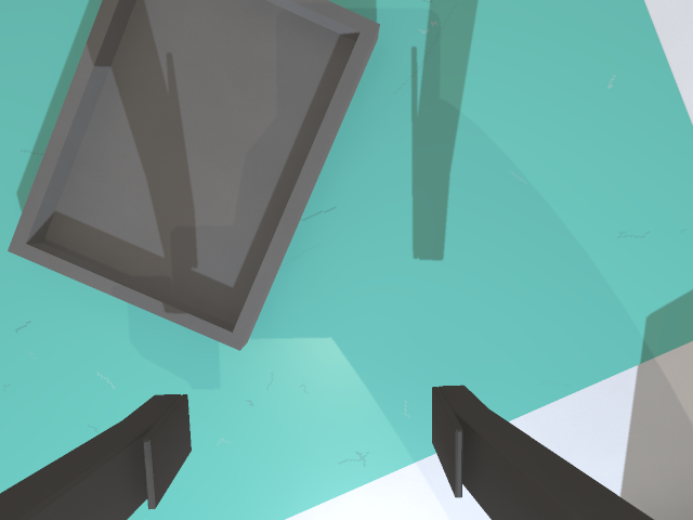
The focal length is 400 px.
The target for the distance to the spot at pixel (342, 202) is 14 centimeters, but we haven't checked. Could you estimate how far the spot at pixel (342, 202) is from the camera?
16 centimeters

